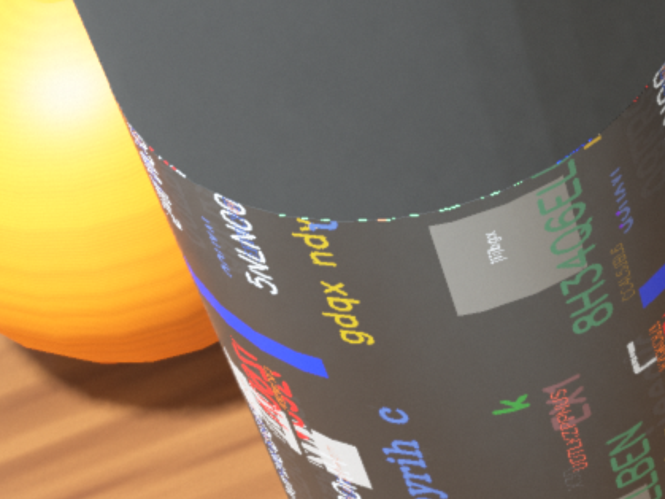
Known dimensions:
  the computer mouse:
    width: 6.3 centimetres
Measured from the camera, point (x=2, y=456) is 55.8 centimetres away.
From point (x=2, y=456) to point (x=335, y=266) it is 18.2 centimetres.
